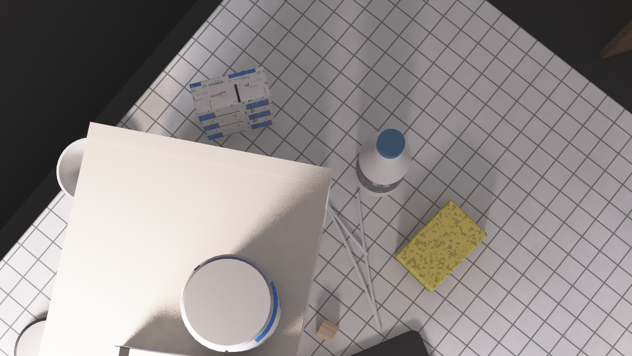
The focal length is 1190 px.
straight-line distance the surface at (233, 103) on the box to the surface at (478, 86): 0.35 meters.
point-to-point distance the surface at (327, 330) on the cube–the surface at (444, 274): 0.16 meters.
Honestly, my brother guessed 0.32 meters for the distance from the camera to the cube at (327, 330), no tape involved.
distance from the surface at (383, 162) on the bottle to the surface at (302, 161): 0.21 meters.
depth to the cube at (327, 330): 1.45 meters.
